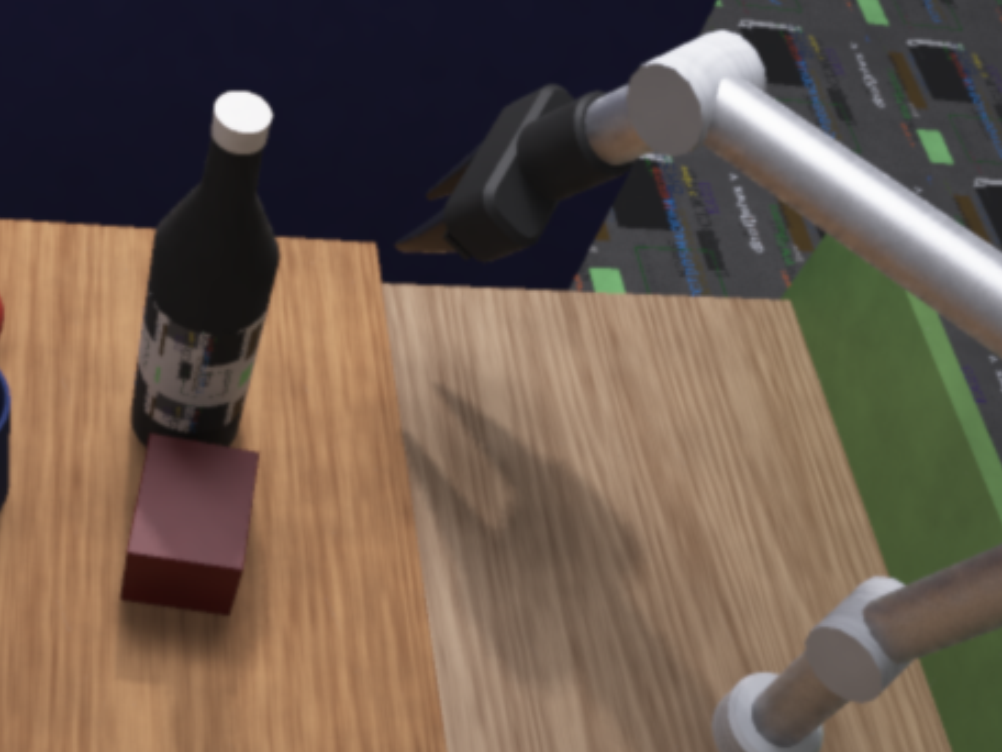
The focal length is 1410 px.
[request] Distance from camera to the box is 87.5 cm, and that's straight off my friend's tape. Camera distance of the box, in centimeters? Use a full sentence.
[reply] The z-distance from the camera to the box is 87.5 cm.
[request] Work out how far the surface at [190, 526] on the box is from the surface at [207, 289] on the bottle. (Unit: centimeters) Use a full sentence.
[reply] As the crow flies, the surface at [190, 526] on the box to the surface at [207, 289] on the bottle is 15.4 cm.
